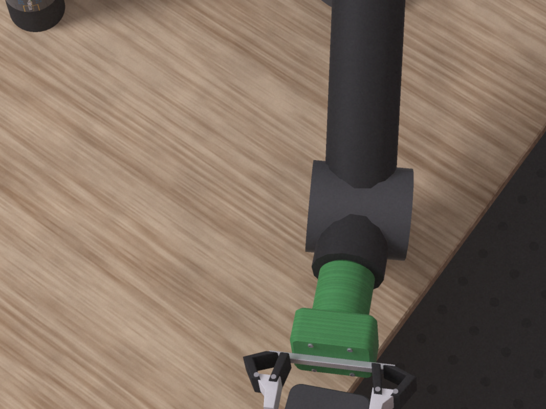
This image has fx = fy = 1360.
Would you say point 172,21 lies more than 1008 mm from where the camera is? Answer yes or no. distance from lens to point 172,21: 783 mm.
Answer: no
